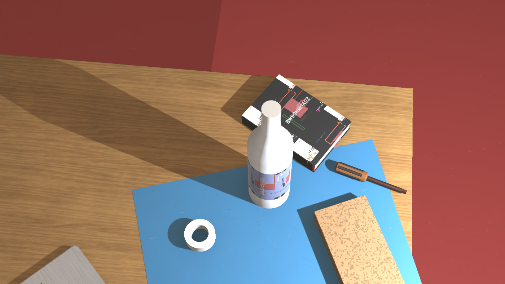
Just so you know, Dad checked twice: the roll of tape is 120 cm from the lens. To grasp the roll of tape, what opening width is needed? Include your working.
Depth = 120.0 cm (your figure)
Edges: (185, 238), (214, 231)
Size in pixels = √((214 − 185)² + (238 − 231)²) = 30 px
Focal length ≈ 740 px
Actual size = depth × size in pixels ÷ focal length = 120.0 × 30 ÷ 740 = 4.9 cm
